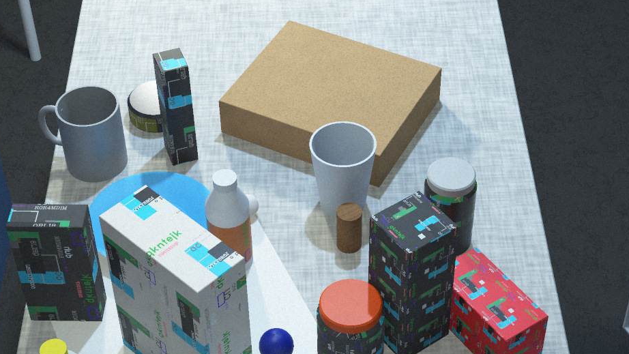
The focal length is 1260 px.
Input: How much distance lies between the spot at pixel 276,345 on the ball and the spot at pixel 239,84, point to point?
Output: About 0.46 meters.
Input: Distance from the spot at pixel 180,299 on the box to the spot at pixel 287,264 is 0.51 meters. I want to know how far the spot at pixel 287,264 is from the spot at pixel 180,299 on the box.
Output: 0.51 meters.
